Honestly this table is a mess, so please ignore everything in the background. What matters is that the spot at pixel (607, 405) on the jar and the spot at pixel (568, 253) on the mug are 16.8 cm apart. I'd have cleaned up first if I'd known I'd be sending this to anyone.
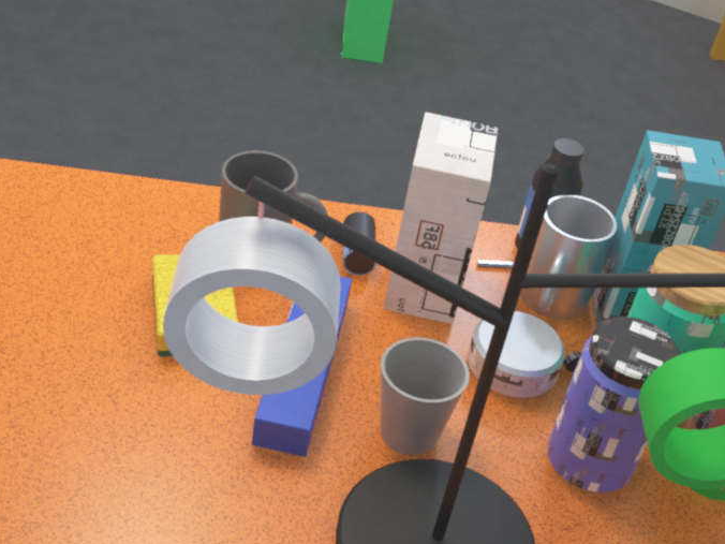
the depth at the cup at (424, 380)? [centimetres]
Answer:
74.2 cm
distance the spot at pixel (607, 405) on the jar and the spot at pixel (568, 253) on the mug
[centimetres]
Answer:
16.8 cm
